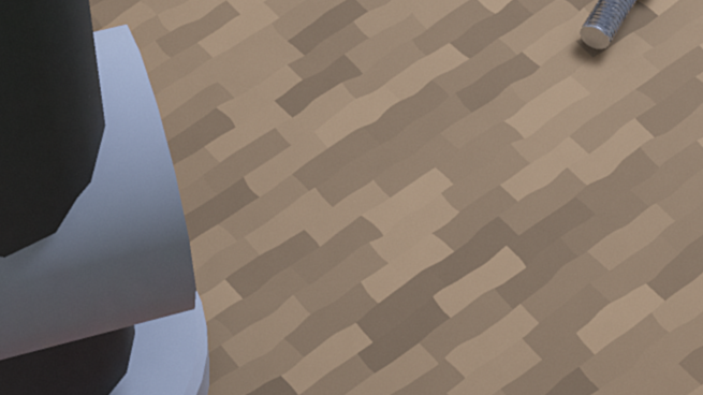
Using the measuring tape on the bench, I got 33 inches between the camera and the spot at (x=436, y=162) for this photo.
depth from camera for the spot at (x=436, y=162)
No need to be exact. 33 inches.
